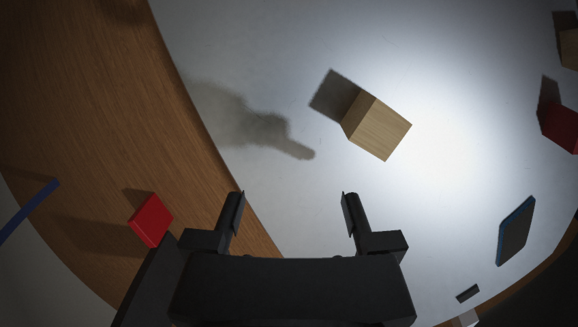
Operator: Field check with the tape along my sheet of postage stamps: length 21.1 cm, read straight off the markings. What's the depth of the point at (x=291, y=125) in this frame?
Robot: 14.7 cm
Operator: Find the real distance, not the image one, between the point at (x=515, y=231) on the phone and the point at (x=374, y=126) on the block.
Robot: 32.8 cm
